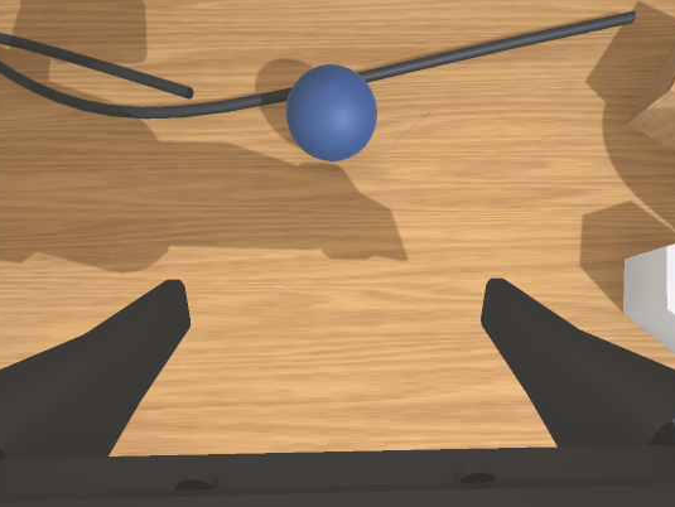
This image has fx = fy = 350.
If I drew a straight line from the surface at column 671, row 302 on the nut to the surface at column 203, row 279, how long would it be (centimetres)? Straight line: 17.2 cm.
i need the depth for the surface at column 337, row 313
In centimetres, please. The depth is 14 cm.
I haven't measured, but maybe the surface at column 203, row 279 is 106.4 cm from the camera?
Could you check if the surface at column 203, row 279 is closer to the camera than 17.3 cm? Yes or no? Yes
